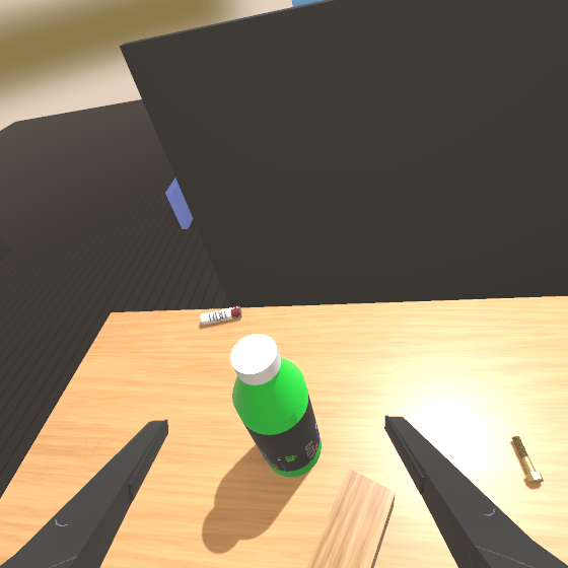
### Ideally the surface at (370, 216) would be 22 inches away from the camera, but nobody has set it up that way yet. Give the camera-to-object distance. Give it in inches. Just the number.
29

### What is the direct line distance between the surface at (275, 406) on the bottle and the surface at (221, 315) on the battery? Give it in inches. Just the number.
8.8

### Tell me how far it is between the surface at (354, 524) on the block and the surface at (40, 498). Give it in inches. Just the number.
11.5

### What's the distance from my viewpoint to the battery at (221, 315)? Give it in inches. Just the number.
17.3

